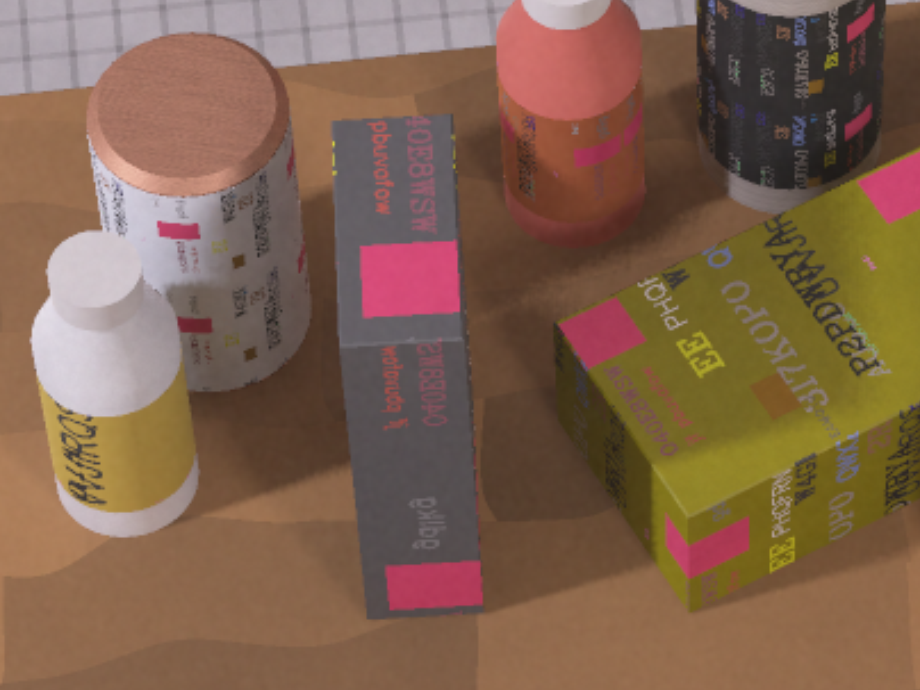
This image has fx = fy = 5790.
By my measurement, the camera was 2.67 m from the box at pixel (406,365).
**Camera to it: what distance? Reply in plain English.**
That's given as 2.67 m.

